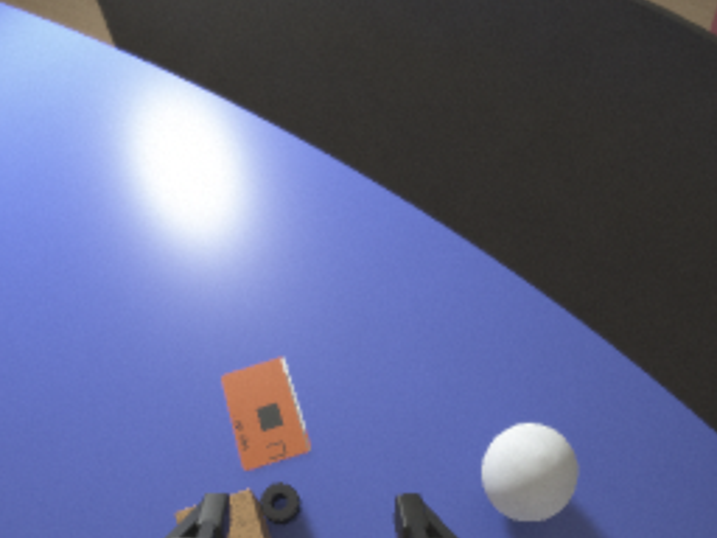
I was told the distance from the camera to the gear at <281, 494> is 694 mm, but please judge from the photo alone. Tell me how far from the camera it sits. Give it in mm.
Looks like 387 mm.
